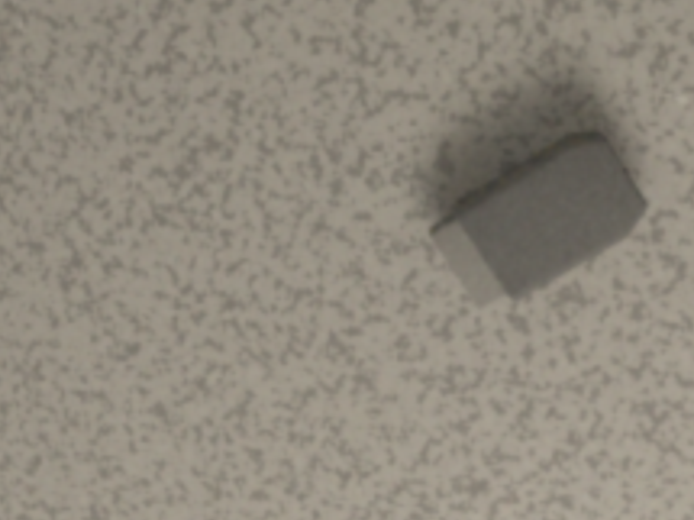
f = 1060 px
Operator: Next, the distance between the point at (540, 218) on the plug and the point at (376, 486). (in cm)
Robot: about 7.8 centimetres
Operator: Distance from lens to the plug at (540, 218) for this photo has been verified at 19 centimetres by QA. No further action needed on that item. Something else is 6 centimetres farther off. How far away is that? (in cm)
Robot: 25 centimetres
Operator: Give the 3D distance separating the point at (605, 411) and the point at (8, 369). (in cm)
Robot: about 13.3 centimetres
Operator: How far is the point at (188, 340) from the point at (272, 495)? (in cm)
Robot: about 3.9 centimetres
